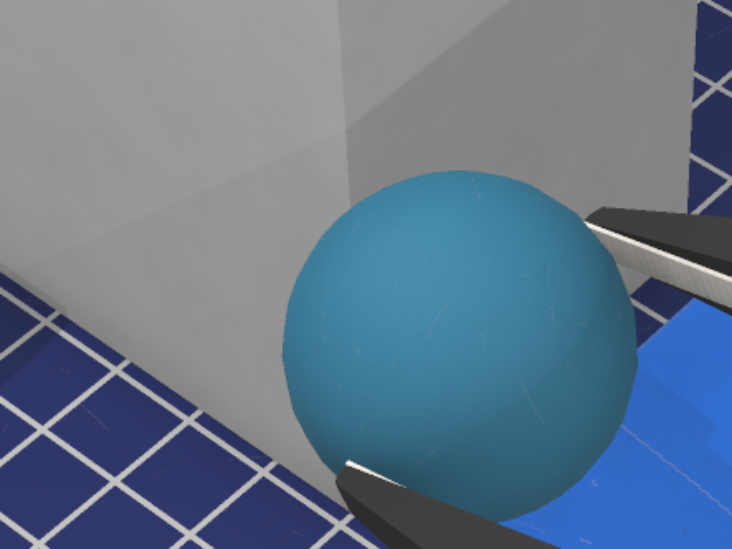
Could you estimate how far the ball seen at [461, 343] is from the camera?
56.5 centimetres

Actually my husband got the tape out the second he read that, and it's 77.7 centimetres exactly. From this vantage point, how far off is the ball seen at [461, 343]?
77.7 centimetres

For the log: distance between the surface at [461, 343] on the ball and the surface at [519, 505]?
5.2 centimetres

